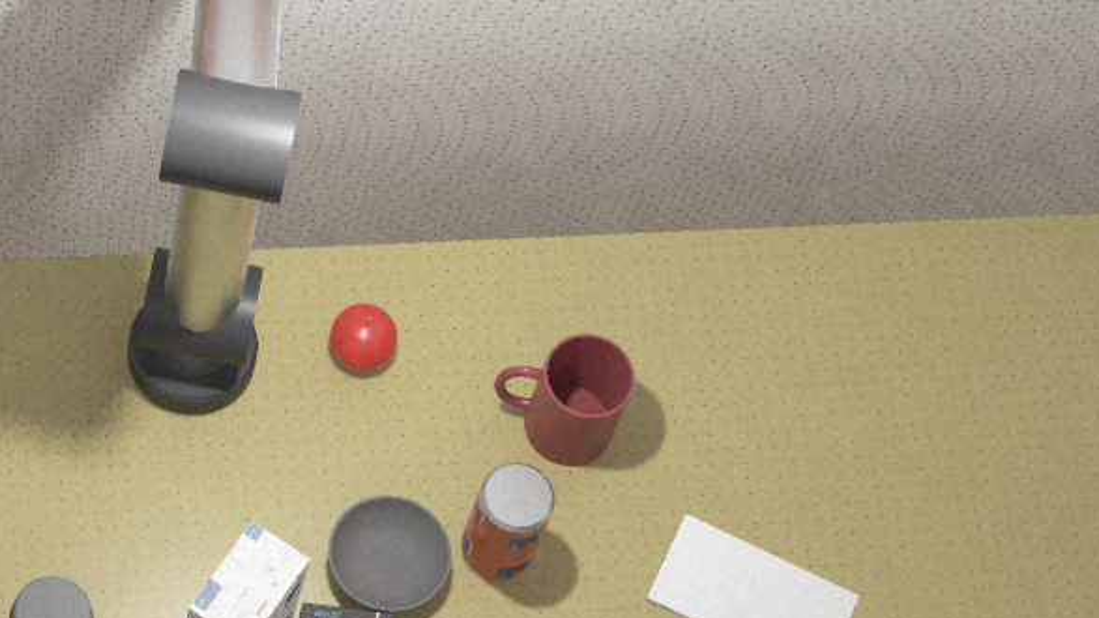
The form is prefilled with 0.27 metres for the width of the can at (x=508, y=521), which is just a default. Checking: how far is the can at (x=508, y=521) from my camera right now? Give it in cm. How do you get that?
Real size ~ 6.3 cm
Edge pixels: (474, 508), (541, 535)
Apparent size = sqrt((541 - 474)**2 + (535 - 508)**2) = 72 px
Focal length ~ 3590 px
Distance = focal length * real size / apparent size = 3590 * 6.3 / 72 = 314.1 cm
